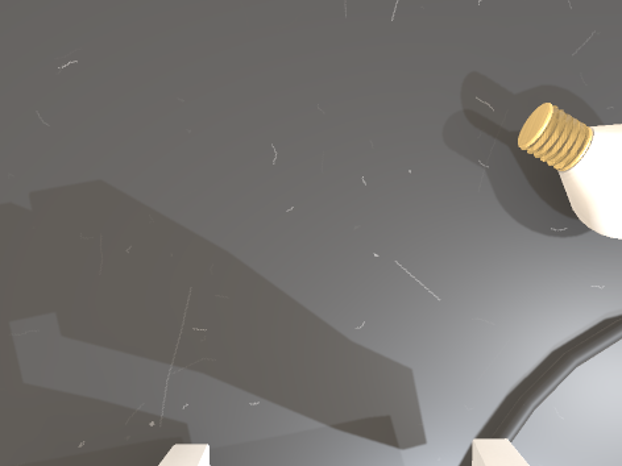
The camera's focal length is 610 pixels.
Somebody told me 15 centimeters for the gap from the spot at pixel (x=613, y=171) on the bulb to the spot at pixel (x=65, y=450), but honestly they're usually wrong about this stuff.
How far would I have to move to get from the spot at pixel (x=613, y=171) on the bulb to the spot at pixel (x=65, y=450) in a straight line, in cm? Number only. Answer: 15.2
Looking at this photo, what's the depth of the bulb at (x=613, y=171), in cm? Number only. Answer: 15.6
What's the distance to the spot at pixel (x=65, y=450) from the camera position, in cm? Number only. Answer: 14.4
